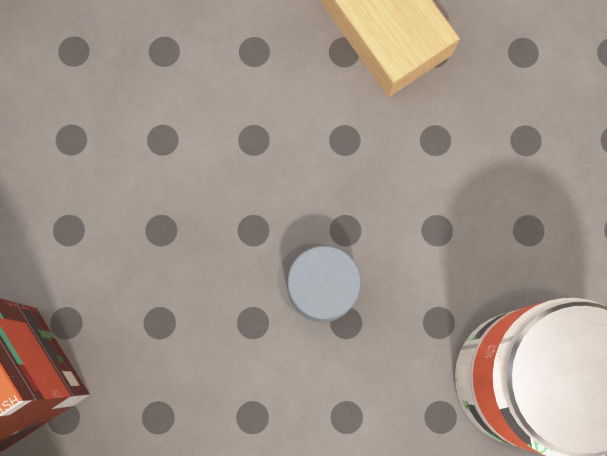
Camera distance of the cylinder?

0.604 meters

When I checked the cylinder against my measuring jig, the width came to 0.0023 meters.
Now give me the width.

0.0023 meters can't be right. It looks like about 0.041 meters.

